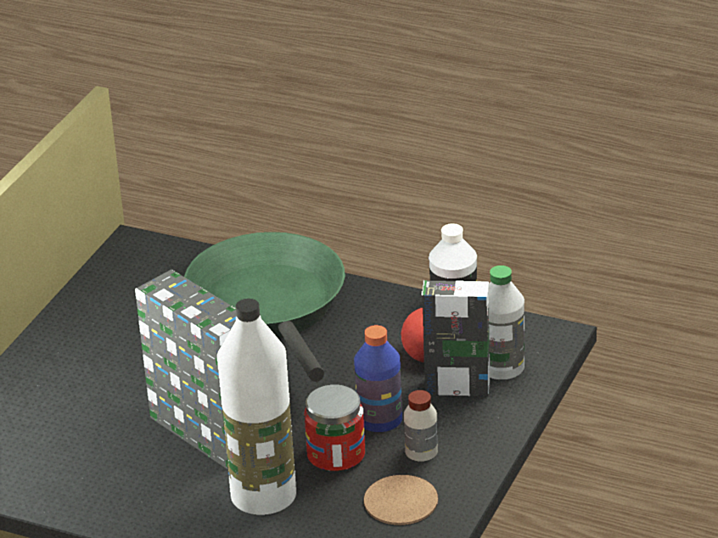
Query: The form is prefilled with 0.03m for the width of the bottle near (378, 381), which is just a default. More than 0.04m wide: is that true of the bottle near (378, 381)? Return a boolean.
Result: true
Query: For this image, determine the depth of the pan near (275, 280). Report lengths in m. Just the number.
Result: 3.65
